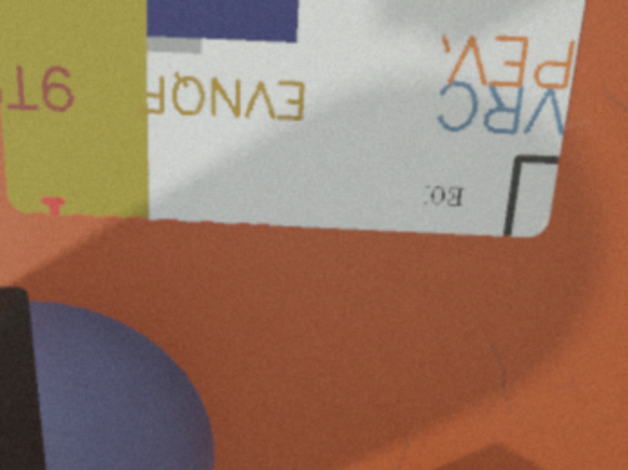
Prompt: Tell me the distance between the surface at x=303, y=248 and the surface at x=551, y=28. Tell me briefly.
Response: Somewhere around 51 mm.

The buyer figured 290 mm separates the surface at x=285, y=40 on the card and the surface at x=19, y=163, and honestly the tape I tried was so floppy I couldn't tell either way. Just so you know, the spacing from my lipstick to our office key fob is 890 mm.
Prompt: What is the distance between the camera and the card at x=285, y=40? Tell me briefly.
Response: 147 mm or so.

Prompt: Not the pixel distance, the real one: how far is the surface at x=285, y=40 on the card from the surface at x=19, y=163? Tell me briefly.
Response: My estimate is 46 mm.

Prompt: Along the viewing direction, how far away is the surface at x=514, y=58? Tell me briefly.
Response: It's 148 mm away.

